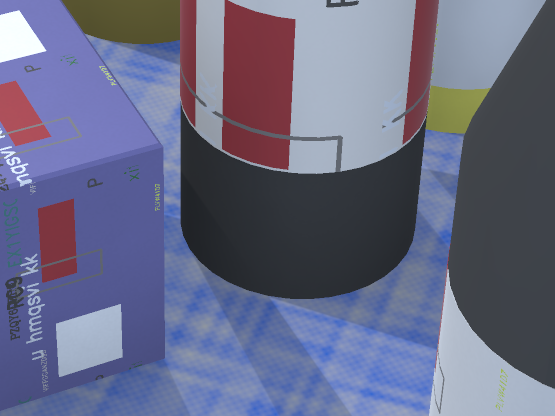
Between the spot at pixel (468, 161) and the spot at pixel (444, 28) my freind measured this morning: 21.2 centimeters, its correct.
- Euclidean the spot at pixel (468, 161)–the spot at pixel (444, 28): 21.2 centimeters
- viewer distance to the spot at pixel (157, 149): 43 centimeters
